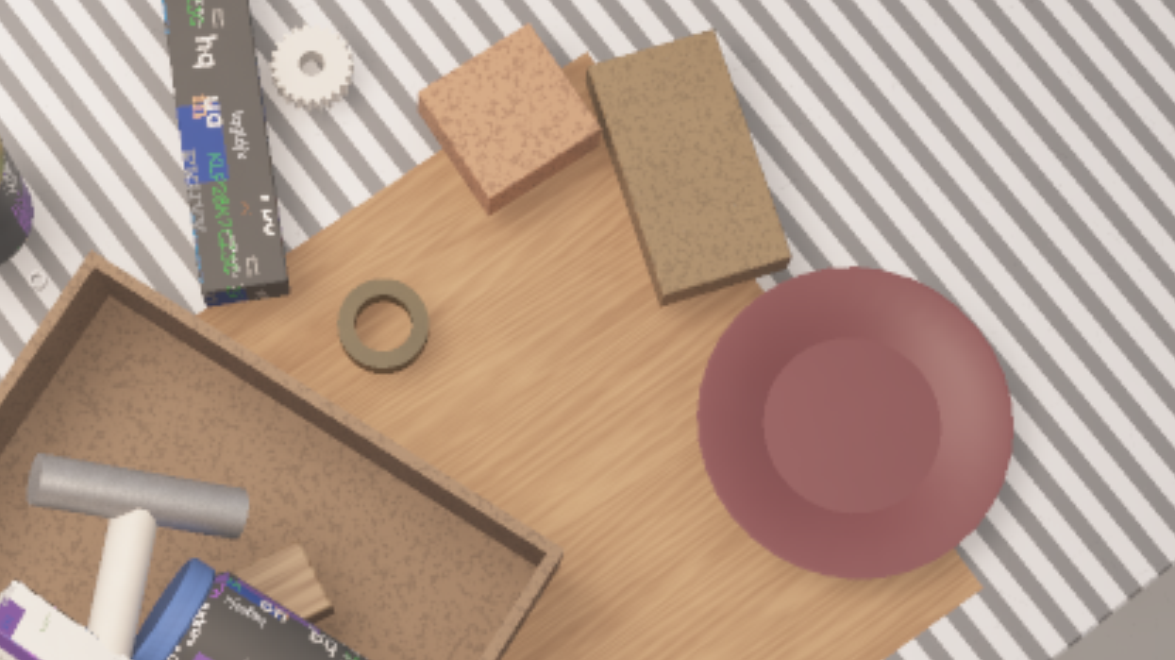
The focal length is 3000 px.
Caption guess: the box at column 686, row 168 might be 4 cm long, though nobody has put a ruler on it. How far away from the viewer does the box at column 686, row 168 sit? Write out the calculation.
Physical span: about 14.1 cm
Edges: (648, 49), (727, 285)
Span in pixels = sqrt((727 - 648)^2 + (285 - 49)^2) = 249 px
Distance = focal length * physical span / span in pixels = 3000 * 14.1 / 249 = 169.9 cm
